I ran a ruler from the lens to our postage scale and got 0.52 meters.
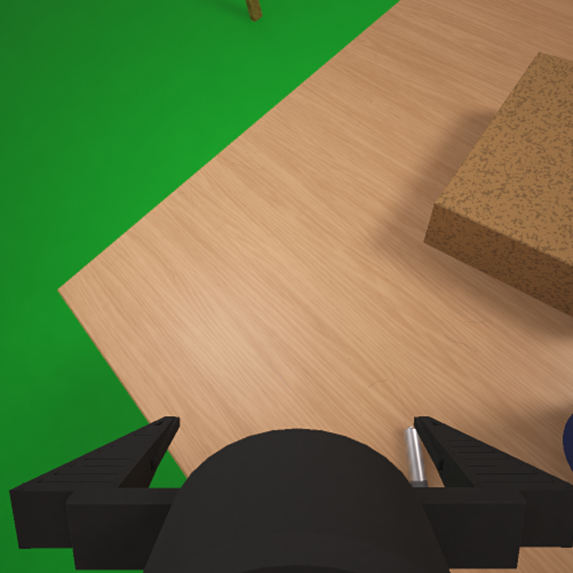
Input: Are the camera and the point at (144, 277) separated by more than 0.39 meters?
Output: no
